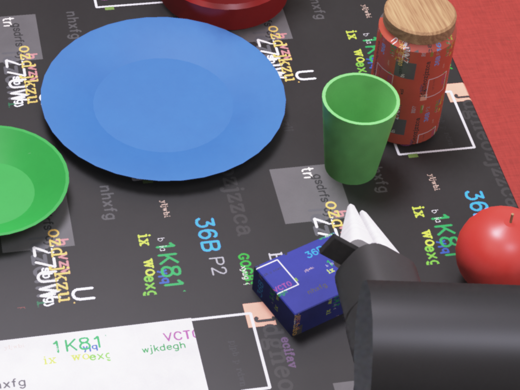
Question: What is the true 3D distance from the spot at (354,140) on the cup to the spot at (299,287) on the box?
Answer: Estimated: 0.16 metres.

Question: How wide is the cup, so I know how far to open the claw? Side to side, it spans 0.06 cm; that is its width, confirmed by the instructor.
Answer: It looks closer to 0.06 metres, so I'd double-check that 0.06 cm.

